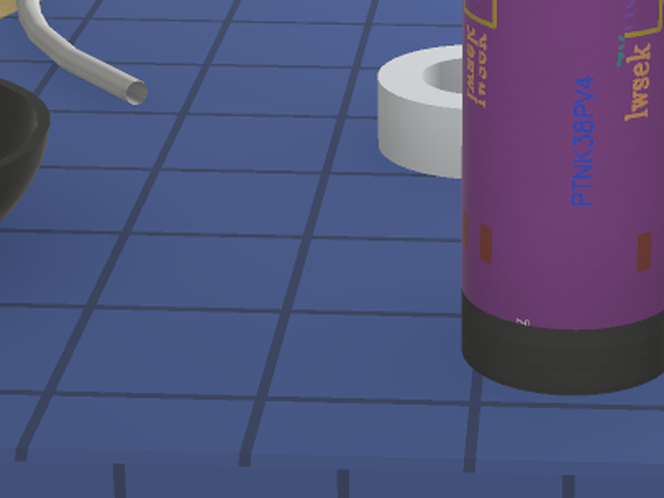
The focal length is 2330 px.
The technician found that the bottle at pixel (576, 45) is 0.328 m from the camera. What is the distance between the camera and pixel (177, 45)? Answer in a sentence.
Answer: It's 0.515 m away.
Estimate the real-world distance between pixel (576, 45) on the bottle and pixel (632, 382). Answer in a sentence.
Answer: I get 0.055 m.
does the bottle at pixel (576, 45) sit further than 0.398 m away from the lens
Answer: No.
